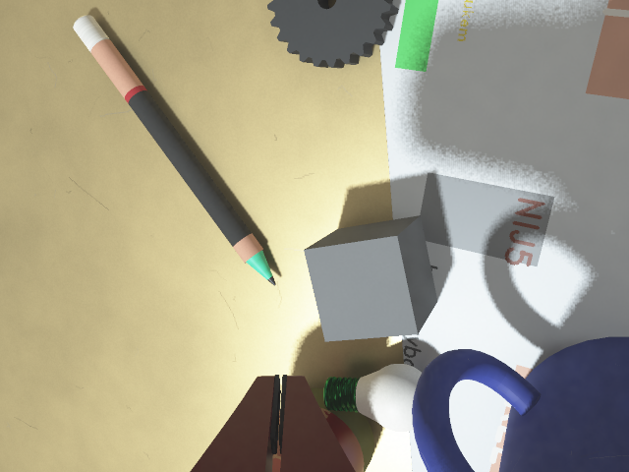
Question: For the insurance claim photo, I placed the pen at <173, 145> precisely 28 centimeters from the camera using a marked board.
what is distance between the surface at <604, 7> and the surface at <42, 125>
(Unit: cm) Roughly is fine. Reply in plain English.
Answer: I get 27 centimeters.

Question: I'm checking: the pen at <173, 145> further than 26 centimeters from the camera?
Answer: yes

